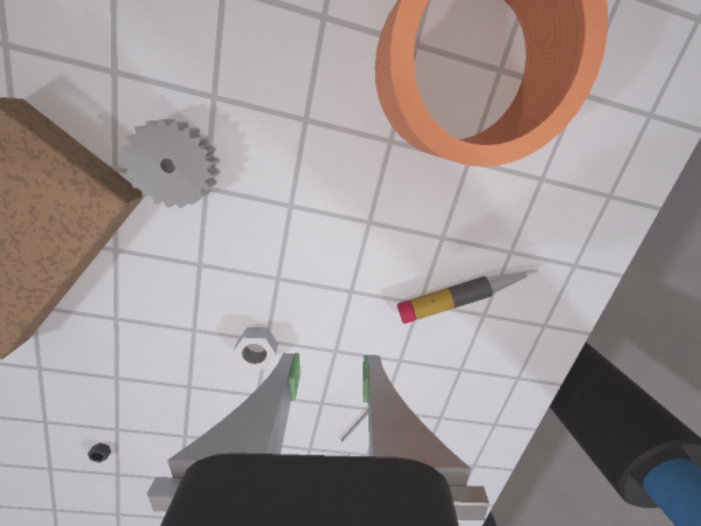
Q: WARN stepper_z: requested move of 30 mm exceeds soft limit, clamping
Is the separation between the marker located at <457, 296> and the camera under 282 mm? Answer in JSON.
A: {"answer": true}
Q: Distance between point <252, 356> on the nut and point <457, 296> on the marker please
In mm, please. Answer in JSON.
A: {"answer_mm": 150}
